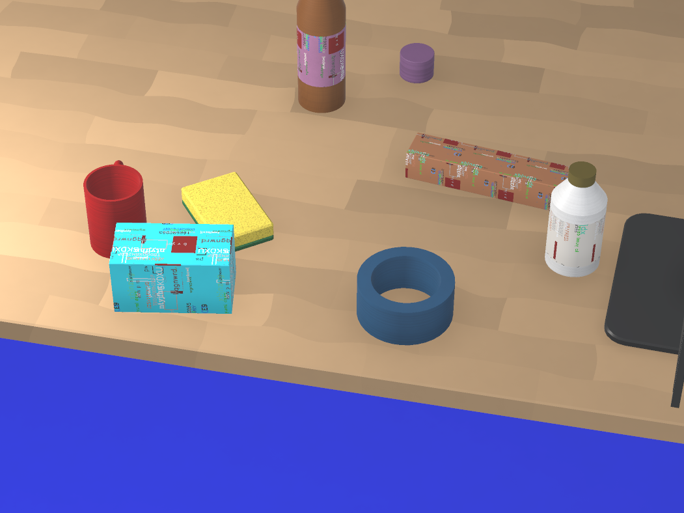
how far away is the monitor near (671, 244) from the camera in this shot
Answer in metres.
About 2.01 m from the camera.
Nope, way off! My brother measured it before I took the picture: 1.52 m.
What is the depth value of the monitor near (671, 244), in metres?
It's 1.52 m away.
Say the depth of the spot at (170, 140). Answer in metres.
That's 1.64 m.
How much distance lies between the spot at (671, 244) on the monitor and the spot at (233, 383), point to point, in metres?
It comes to 0.95 m.
